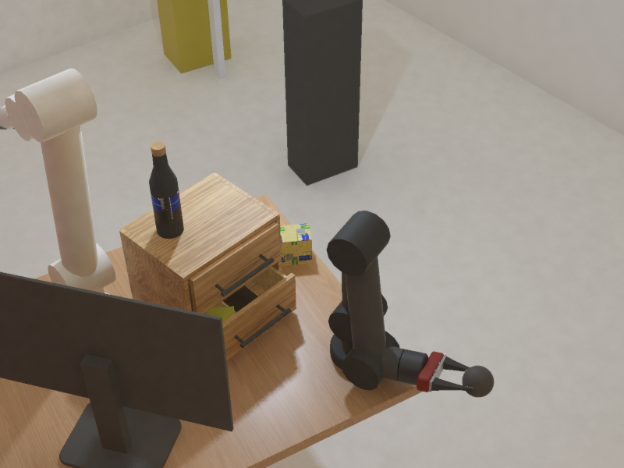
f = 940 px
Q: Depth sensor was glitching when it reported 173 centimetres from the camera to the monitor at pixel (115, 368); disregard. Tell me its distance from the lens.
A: roughly 179 centimetres
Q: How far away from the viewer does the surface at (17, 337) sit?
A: roughly 182 centimetres
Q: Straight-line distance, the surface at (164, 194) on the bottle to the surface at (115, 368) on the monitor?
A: roughly 39 centimetres
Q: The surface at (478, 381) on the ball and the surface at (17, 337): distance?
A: roughly 93 centimetres
